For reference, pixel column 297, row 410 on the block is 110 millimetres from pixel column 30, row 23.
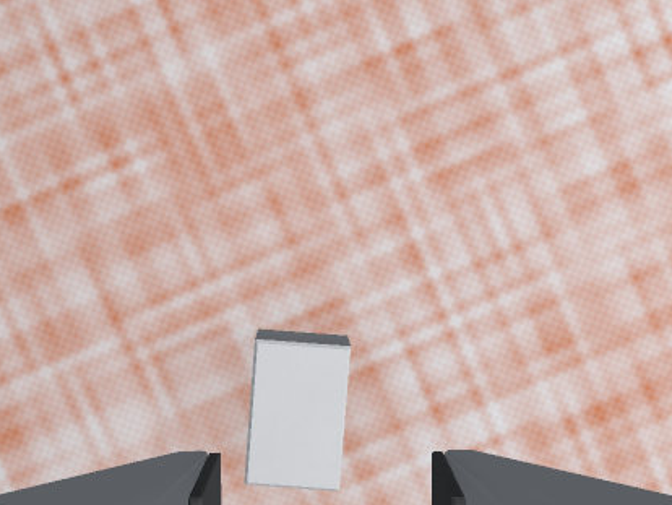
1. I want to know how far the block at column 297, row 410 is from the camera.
199 millimetres
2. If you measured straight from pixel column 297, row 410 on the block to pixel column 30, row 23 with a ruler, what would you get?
110 millimetres
